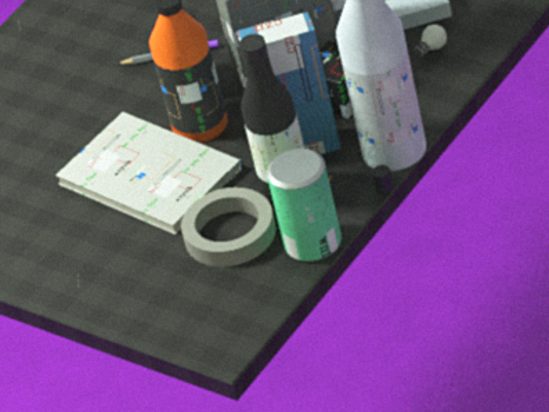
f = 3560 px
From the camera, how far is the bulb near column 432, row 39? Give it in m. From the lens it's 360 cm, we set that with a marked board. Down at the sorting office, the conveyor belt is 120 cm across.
The camera is separated from the bulb near column 432, row 39 by 3.6 m.
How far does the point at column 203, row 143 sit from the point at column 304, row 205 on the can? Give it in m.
Measured in 3D, the distance from the point at column 304, row 205 on the can to the point at column 203, row 143 is 0.24 m.
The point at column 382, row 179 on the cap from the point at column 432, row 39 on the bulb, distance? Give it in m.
A string stretched from the point at column 382, row 179 on the cap to the point at column 432, row 39 on the bulb would measure 0.21 m.
